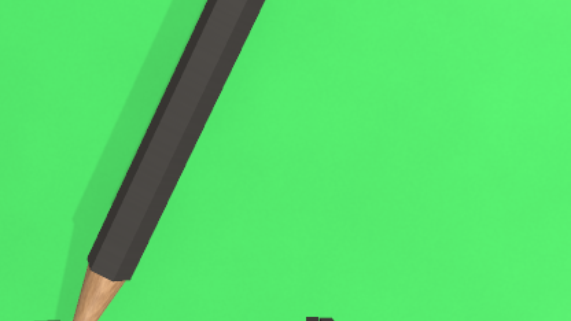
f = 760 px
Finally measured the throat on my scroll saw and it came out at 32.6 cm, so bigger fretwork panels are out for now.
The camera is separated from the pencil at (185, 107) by 14.6 cm.
